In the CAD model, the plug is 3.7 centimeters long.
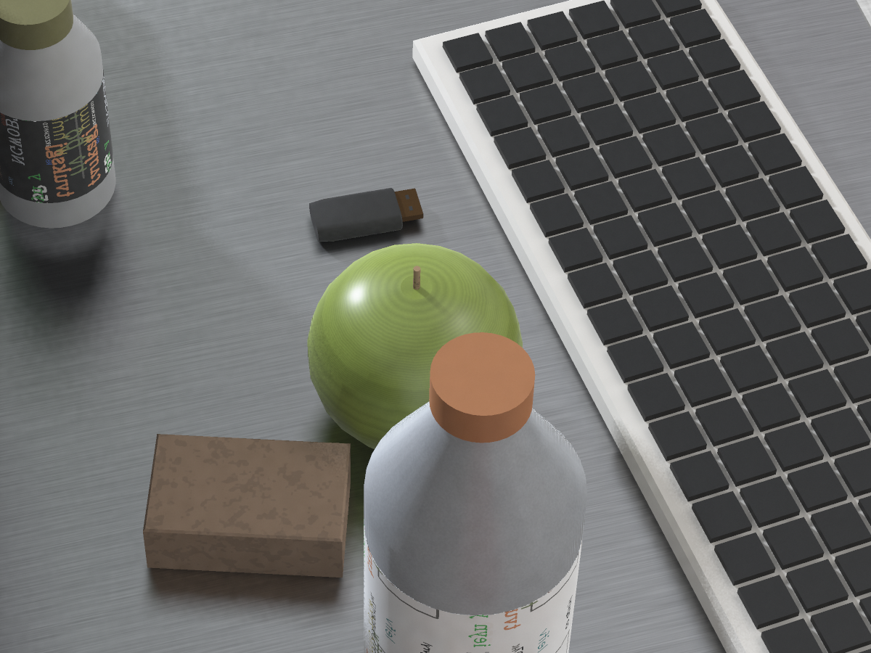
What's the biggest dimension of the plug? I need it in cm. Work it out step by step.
Physical size = 3.7 cm (given)
There's nothing to calculate: the length is 3.7 cm.
